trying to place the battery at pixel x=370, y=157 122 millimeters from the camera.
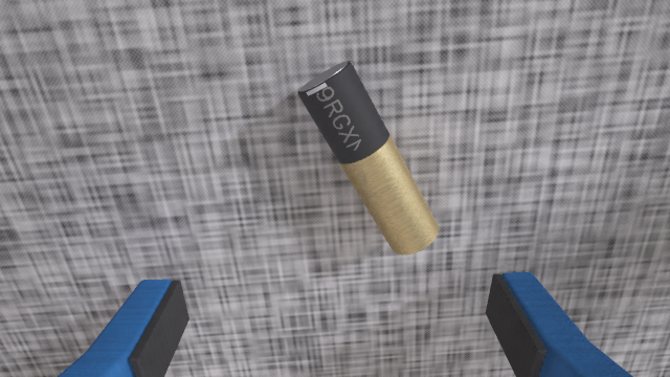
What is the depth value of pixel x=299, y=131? Estimated at 103 millimeters.
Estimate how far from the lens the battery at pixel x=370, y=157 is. Around 92 millimeters.
